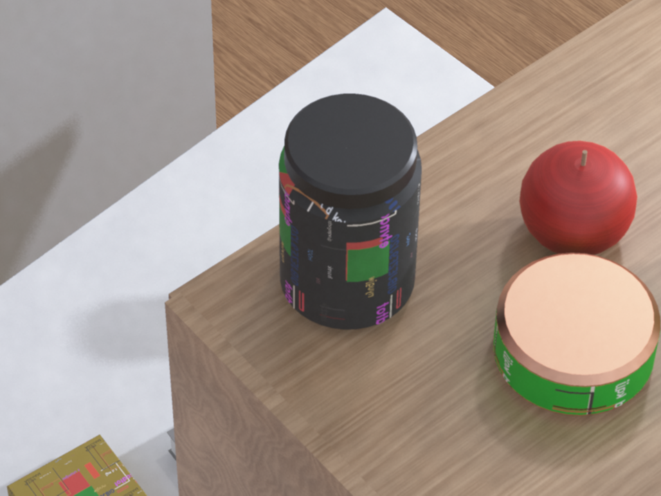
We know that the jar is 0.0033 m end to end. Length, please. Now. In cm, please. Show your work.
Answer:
0.0033 m can't be right, so I'll go by the picture.
Depth ≈ 124.7 cm
Opposite edges: (350, 93), (350, 329)
Size in the image = 329 - 93 = 236 px
Focal length ≈ 2430 px
Actual size = depth · size in the image / focal length = 124.7 · 236 / 2430 = 12.1 cm
